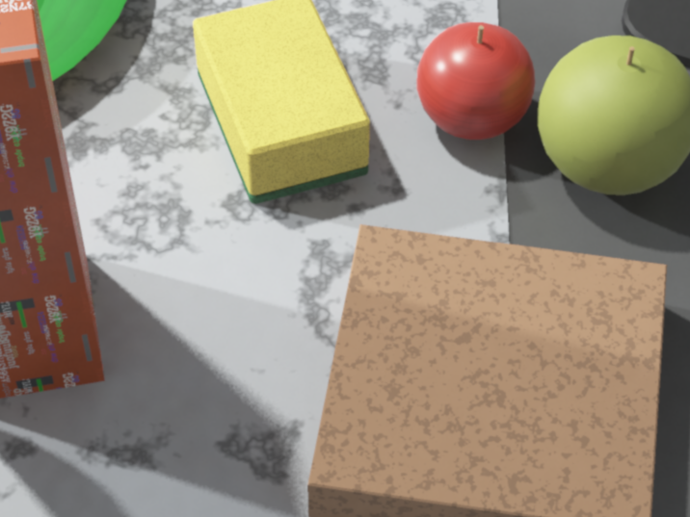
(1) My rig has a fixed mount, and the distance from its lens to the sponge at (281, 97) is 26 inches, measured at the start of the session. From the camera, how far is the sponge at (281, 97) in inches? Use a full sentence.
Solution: The sponge at (281, 97) has a depth from the camera of 26 inches.
